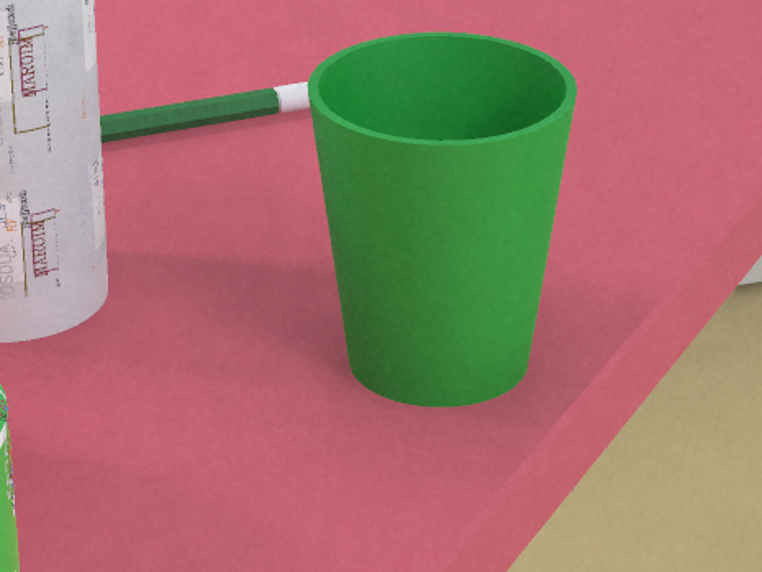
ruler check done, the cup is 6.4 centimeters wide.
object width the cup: 6.4 centimeters
